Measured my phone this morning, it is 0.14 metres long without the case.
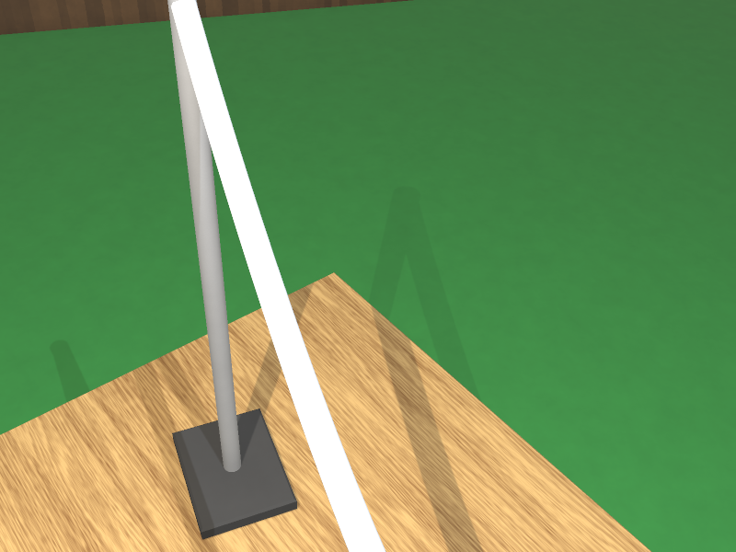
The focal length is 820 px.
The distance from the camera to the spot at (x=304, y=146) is 2.52 metres.
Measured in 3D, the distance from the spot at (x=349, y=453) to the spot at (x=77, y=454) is 0.24 metres.
